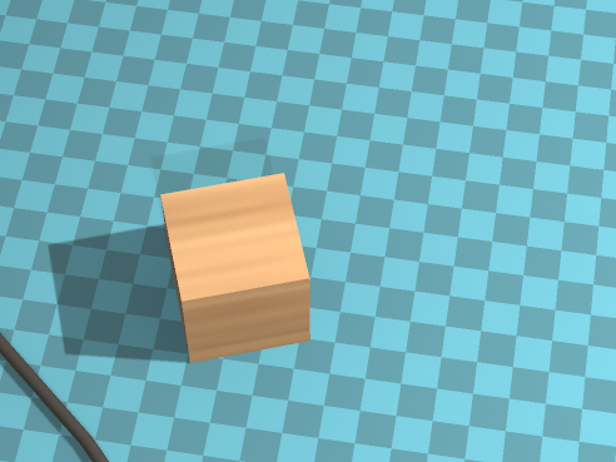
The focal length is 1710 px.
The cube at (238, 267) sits 374 mm from the camera.
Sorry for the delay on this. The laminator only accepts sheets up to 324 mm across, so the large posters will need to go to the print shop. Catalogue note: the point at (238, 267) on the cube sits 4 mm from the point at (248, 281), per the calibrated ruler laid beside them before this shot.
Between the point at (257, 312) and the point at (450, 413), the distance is 48 mm.
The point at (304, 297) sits 364 mm from the camera.
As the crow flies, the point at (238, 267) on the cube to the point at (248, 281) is 4 mm.
